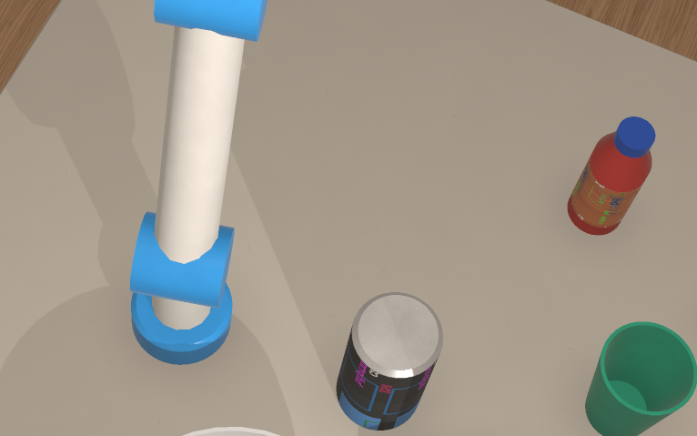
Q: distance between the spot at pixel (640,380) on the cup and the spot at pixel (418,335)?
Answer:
221 millimetres.
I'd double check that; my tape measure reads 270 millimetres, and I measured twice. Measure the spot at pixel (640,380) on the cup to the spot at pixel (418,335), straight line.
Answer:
270 millimetres.
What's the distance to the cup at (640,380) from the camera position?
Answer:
1455 millimetres.
